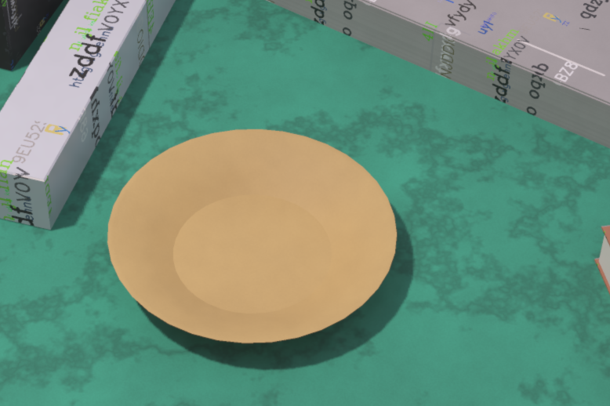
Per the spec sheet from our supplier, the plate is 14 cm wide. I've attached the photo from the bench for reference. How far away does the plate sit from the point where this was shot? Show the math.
Physical size = 14.0 cm (from the question)
Edges: (108, 236), (396, 236)
Size in pixels = 396 − 108 = 288 px
Focal length ≈ 1590 px
Depth = focal length × physical size ÷ size in pixels = 1590 × 14.0 ÷ 288 = 77.3 cm
